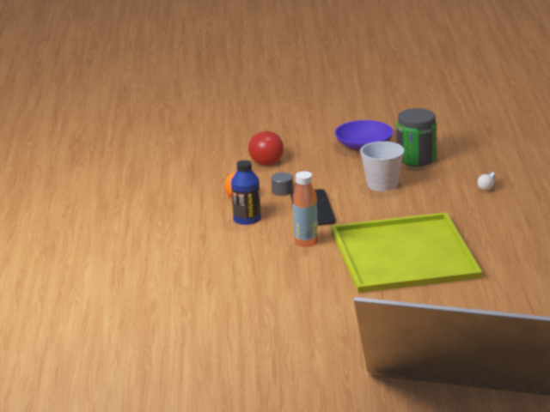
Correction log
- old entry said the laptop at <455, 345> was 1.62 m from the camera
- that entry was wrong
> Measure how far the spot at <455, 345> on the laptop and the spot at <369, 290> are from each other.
0.4 m
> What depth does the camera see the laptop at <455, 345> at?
2.5 m
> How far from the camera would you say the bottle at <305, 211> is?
3.01 m
